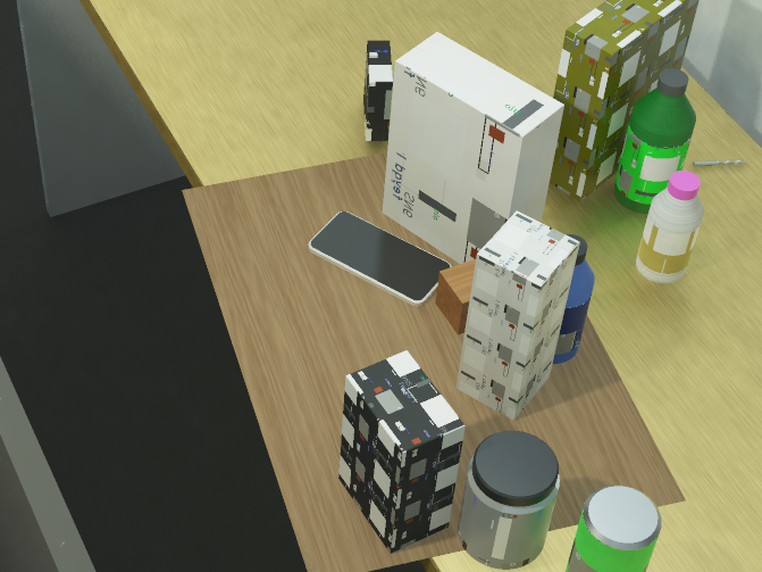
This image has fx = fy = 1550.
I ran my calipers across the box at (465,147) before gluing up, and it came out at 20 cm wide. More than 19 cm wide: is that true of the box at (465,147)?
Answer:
Yes
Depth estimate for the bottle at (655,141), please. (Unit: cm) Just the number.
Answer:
187
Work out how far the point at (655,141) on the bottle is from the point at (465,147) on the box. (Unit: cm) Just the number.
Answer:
26
